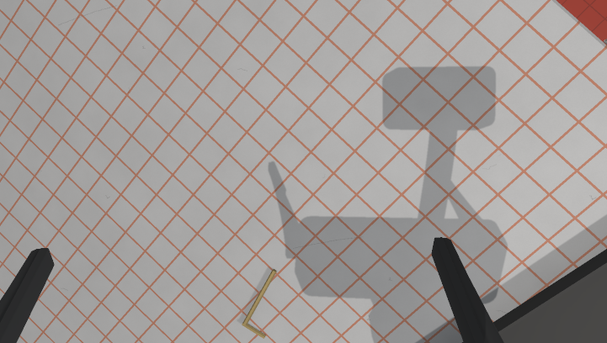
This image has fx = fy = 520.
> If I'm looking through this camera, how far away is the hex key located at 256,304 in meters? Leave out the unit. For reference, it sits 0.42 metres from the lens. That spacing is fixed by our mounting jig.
0.42
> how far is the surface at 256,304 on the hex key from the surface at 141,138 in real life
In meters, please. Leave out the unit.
0.164
